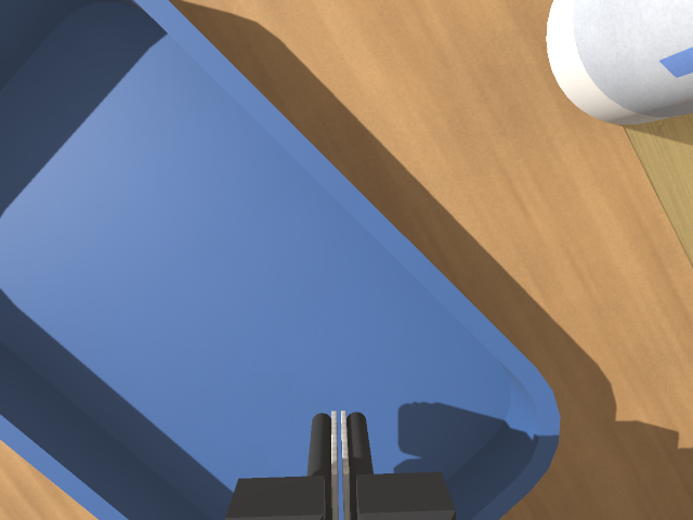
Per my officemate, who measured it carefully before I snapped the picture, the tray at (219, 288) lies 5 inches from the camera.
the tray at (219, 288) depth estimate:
5 inches
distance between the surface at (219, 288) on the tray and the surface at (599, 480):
5 inches
